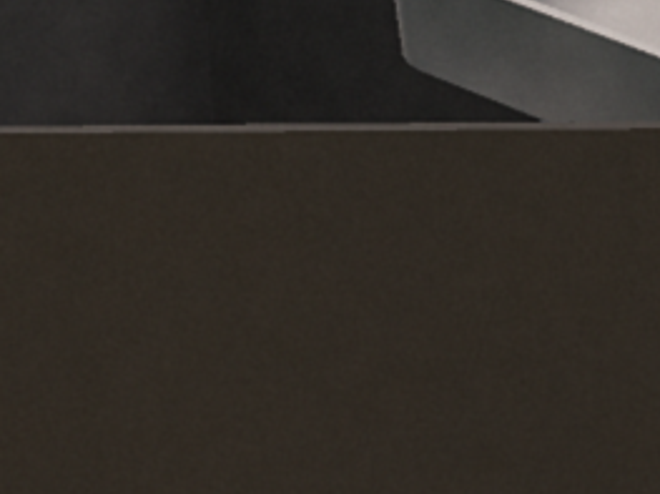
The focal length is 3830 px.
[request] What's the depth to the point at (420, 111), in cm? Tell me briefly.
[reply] The camera is separated from the point at (420, 111) by 120.3cm.
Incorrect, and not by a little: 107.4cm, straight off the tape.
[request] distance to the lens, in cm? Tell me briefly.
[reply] The distance from the camera to the point at (420, 111) is 107.4cm.
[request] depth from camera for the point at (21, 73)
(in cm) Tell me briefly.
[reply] The camera sees the point at (21, 73) at a depth of 86.9cm.
